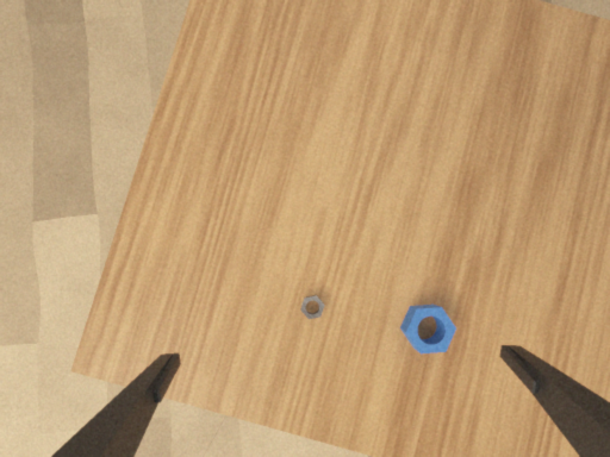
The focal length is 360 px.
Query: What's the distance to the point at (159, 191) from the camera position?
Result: approx. 22.9 cm
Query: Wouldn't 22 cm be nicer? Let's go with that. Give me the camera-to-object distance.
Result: approx. 22.9 cm
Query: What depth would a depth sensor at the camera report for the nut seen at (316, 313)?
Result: approx. 21.8 cm
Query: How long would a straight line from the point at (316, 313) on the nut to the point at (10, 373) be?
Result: approx. 18.8 cm
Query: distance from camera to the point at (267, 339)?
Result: approx. 22.3 cm
